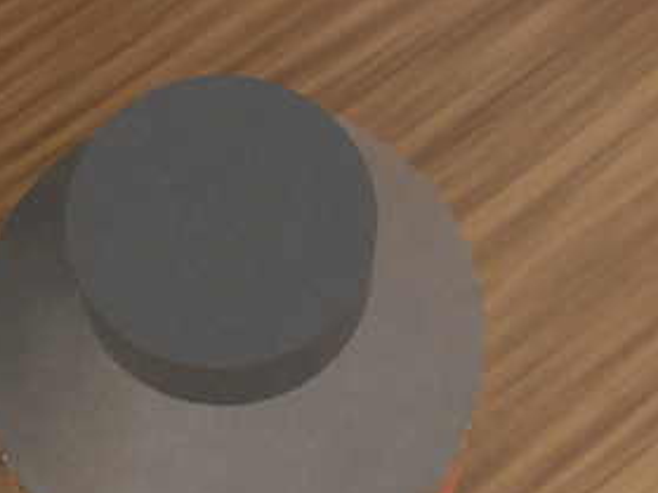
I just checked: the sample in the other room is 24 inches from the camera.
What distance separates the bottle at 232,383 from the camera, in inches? about 9.1 inches
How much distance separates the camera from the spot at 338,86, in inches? about 14.2 inches
